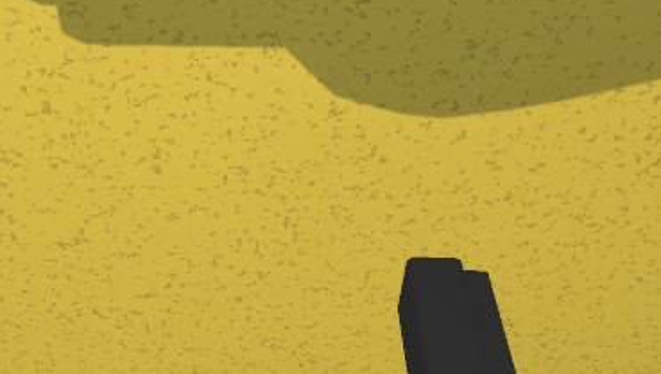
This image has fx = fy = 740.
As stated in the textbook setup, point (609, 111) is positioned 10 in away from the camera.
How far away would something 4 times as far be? 40 in
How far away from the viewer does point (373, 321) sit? 12.9 in
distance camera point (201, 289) 12.1 in
